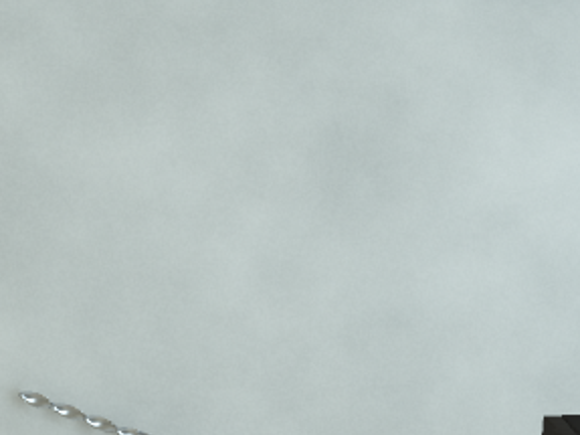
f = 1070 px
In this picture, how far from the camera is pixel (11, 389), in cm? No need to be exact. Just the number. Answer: 26
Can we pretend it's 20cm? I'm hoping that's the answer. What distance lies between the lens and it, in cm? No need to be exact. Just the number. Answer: 26
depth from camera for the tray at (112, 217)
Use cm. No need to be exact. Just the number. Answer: 27
